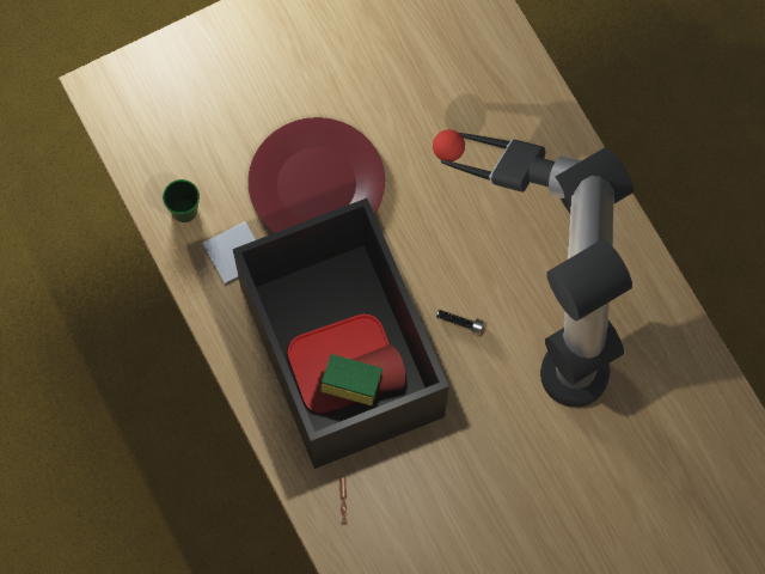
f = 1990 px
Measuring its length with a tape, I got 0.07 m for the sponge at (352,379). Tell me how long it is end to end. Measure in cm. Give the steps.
Real span = 7.0 cm (your figure)
So the length is 7.0 cm.
